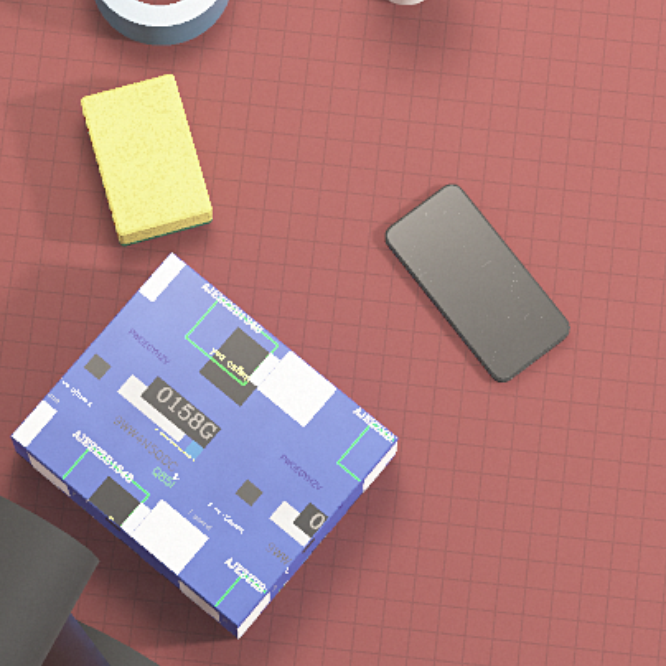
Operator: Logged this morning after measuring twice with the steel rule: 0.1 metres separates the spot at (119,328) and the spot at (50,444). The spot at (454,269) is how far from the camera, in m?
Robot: 2.8
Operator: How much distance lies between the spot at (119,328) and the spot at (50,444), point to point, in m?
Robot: 0.1
